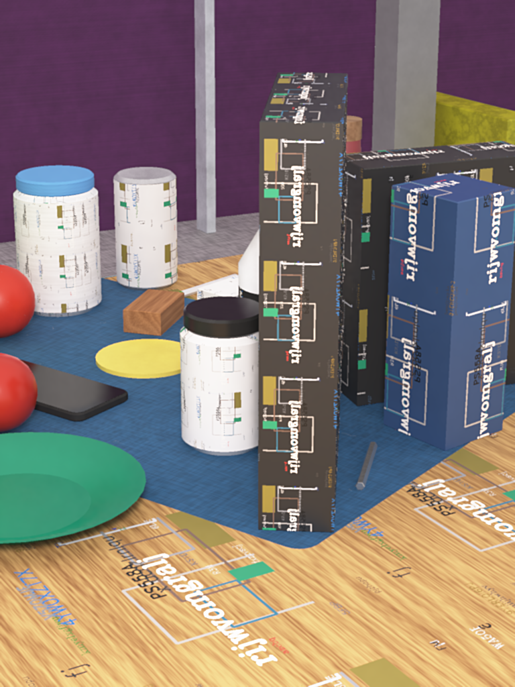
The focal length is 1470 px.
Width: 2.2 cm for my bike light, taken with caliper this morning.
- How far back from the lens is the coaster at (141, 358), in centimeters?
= 137.1
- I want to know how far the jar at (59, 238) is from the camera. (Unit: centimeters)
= 146.3
